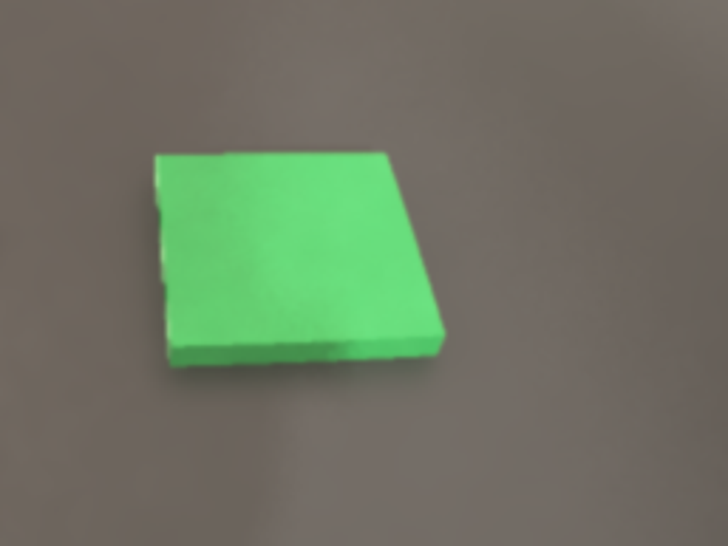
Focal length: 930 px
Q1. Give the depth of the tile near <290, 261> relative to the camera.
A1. 192 millimeters.

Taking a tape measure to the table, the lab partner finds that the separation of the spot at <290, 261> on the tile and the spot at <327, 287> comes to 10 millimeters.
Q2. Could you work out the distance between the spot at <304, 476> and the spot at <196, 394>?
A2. It comes to 27 millimeters.

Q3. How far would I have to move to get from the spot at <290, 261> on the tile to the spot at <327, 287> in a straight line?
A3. It's 10 millimeters, as stated.

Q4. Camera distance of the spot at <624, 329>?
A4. 211 millimeters.

